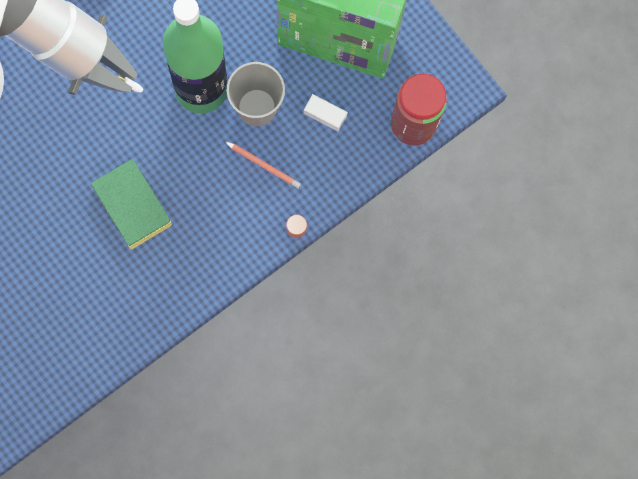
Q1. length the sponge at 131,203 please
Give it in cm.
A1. 11 cm, roughly.

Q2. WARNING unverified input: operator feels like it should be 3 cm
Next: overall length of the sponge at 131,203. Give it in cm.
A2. Around 11 cm long.

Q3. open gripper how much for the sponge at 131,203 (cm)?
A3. roughly 7 cm

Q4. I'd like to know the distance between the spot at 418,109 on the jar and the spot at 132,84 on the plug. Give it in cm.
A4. Looks like 38 cm.

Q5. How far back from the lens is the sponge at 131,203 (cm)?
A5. 179 cm or so.

